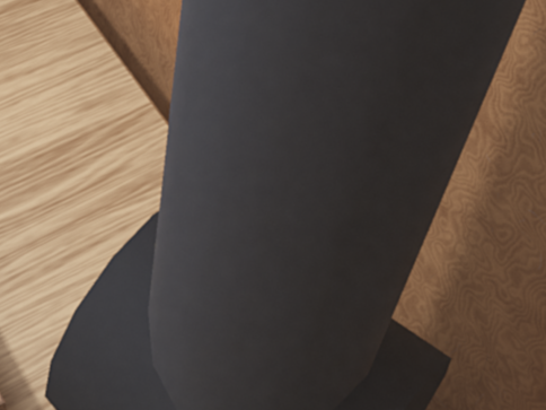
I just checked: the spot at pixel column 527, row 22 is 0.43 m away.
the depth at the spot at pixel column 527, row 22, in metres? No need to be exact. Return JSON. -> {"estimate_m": 0.43}
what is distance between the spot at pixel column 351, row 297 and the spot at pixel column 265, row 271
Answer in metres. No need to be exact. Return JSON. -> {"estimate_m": 0.03}
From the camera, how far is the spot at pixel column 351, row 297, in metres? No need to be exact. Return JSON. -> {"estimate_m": 0.37}
